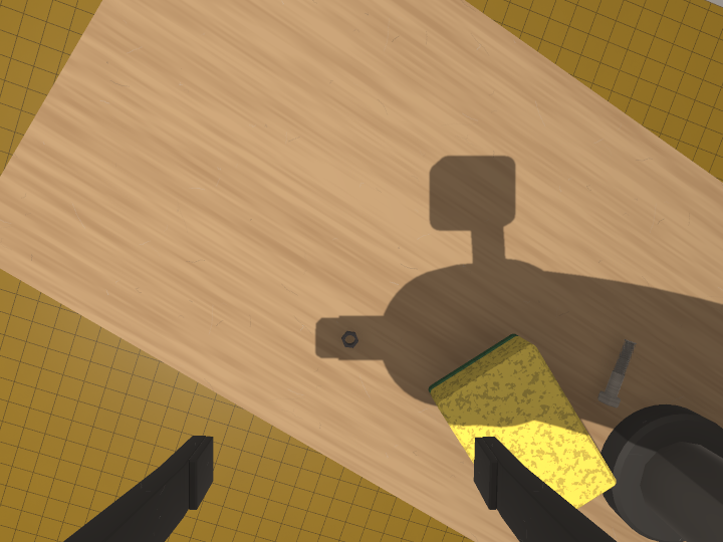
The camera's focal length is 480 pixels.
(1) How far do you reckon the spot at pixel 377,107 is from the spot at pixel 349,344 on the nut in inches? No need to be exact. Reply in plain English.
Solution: The segment joining the spot at pixel 349,344 on the nut and the spot at pixel 377,107 has a length of 6 inches.
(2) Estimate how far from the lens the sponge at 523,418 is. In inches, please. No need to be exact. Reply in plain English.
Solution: The range from the camera to the sponge at 523,418 is 11 inches.
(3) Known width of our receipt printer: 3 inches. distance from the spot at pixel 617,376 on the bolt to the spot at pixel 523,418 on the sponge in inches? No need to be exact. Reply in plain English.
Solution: The distance from the spot at pixel 617,376 on the bolt to the spot at pixel 523,418 on the sponge is 3 inches.
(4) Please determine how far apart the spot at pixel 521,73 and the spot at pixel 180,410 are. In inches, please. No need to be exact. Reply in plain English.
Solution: Between the spot at pixel 521,73 and the spot at pixel 180,410, the distance is 12 inches.
